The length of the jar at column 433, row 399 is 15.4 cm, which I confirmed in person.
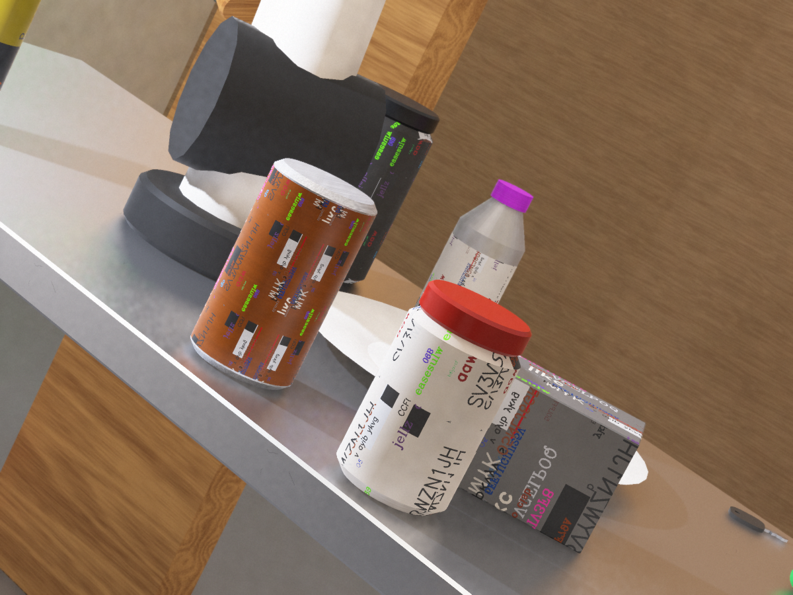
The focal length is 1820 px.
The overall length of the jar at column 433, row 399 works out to 15.4 cm.
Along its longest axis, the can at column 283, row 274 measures 16.4 cm.
